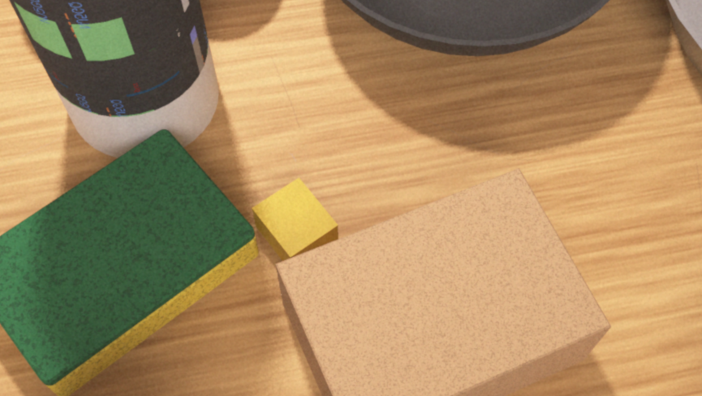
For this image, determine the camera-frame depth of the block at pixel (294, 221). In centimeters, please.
41.1
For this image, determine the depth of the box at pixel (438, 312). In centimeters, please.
36.1
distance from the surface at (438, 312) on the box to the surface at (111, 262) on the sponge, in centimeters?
14.5
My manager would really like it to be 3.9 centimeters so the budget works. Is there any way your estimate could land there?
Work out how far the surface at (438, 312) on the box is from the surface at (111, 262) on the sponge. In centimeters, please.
14.5
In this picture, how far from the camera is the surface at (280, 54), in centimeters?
47.7
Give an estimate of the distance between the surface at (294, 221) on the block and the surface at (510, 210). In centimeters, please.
9.9
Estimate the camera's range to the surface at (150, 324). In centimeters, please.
39.6
